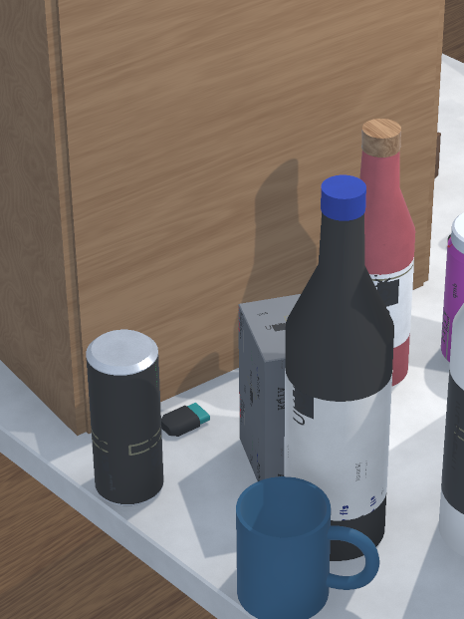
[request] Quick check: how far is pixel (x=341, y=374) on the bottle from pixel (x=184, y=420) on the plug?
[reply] 0.25 m
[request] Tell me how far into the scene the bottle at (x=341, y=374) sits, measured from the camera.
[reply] 1.29 m
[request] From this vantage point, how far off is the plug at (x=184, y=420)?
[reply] 1.51 m
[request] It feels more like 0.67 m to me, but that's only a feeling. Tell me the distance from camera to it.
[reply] 1.51 m
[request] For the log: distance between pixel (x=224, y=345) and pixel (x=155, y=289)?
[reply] 0.11 m
